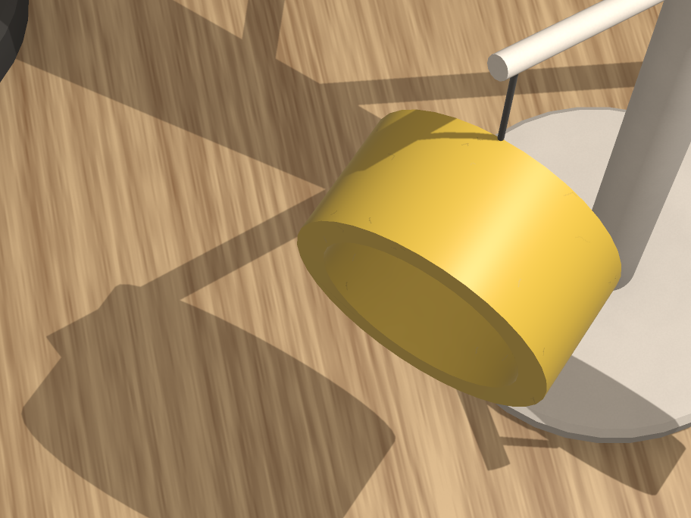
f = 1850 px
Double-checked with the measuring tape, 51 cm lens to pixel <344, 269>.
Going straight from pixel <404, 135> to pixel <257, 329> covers 19.4 cm.
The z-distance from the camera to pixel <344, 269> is 51 cm.
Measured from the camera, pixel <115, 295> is 66.1 cm away.
